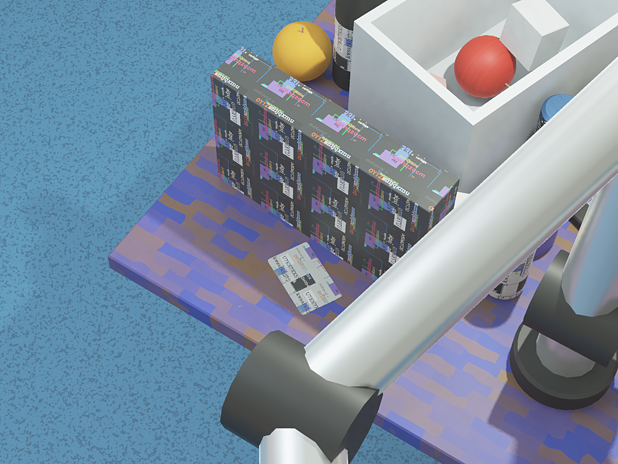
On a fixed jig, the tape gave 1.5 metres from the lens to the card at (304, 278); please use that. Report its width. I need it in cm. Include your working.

Depth = 150.0 cm (given)
Edges: (285, 290), (322, 266)
Size in the image = sqrt((322 - 285)^2 + (290 - 266)^2) = 44 px
Focal length: about 1200 px
Actual size = depth * size in the image / focal length = 150.0 * 44 / 1200 = 5.5 cm
